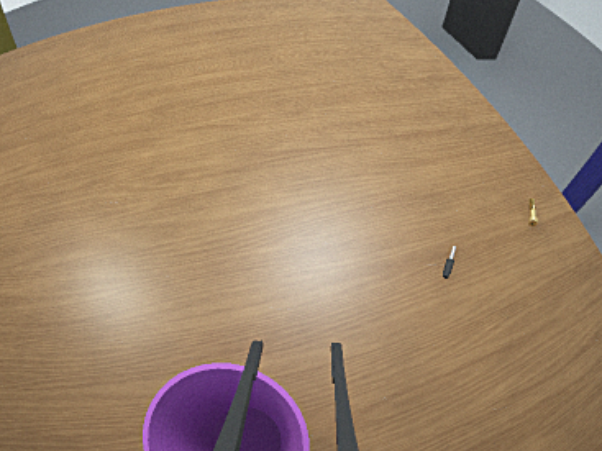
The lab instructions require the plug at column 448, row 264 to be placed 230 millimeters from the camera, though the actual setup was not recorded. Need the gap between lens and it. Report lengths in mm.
335 millimeters
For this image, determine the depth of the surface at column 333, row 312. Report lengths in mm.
315 millimeters
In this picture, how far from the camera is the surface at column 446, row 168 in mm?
418 millimeters
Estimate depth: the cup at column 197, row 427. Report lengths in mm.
219 millimeters
